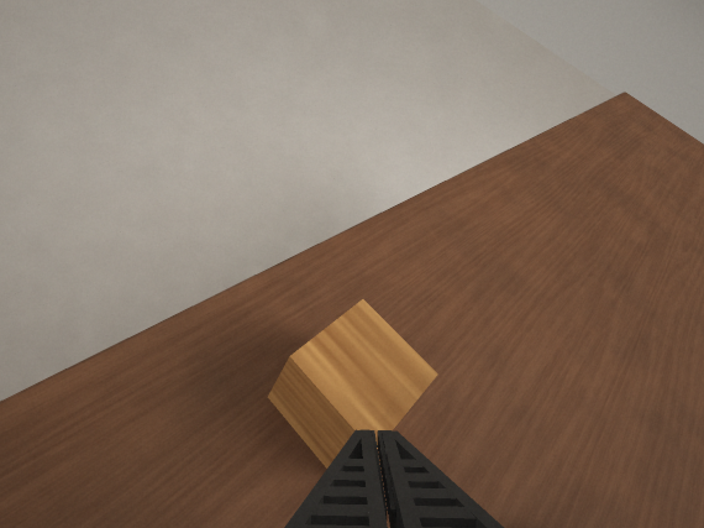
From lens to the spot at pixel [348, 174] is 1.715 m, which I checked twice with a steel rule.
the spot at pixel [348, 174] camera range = 1.715 m
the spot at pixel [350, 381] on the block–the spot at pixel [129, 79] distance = 1.888 m
